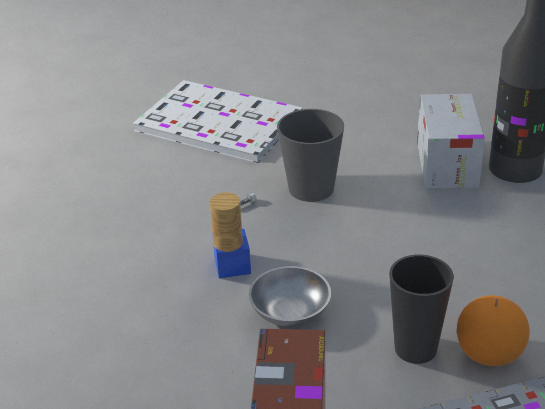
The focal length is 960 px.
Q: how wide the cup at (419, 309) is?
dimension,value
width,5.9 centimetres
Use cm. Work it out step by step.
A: Real size = 5.9 cm (your figure)
There's nothing to calculate: the width is 5.9 cm.
